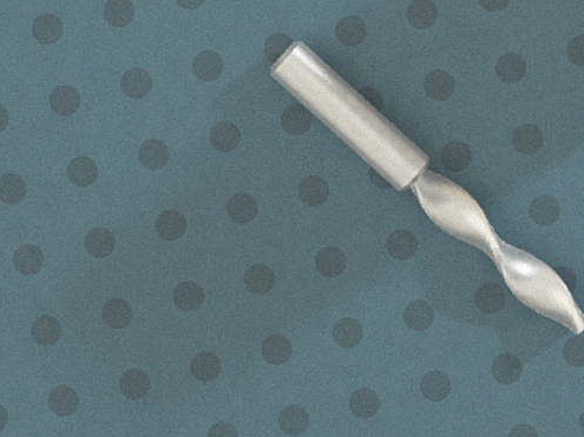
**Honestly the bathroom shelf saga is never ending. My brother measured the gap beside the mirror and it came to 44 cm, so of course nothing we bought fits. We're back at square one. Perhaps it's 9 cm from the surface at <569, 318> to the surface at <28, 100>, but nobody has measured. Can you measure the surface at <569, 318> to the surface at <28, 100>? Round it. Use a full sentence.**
Measured point to point, the surface at <569, 318> and the surface at <28, 100> are 11 cm apart.

